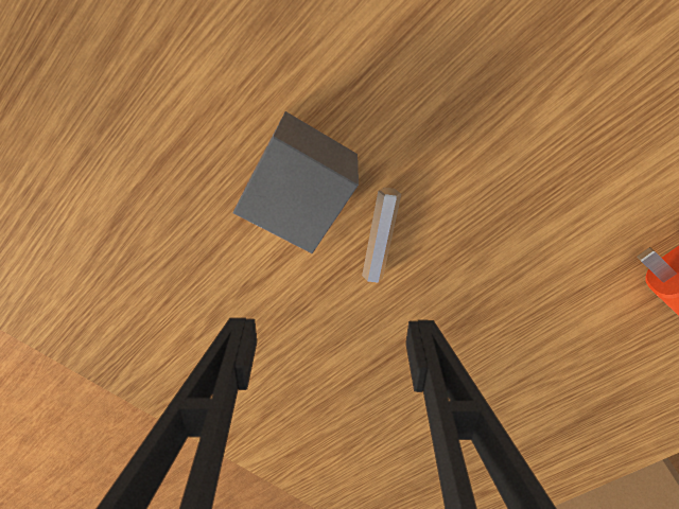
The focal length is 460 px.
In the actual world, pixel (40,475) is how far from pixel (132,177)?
Roughly 1719 mm.
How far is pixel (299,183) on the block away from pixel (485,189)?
Roughly 81 mm.
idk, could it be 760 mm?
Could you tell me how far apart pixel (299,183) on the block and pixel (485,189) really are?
Roughly 81 mm.
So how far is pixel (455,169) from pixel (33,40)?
Roughly 163 mm.
